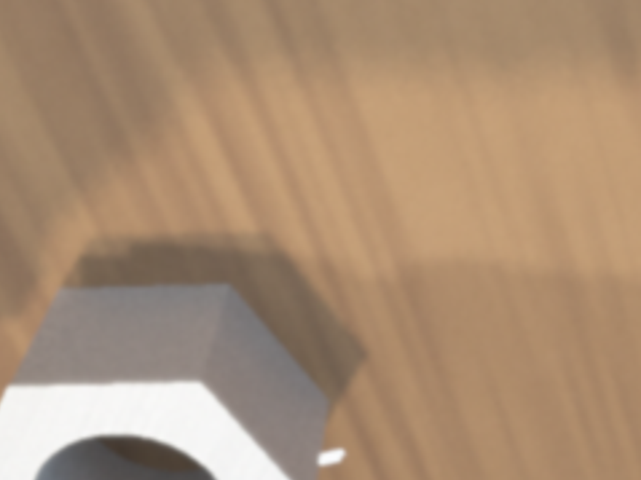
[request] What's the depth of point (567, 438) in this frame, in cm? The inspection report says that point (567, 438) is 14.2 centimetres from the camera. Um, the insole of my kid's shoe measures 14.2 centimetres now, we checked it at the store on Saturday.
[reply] 14.2
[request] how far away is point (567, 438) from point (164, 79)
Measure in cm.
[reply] 6
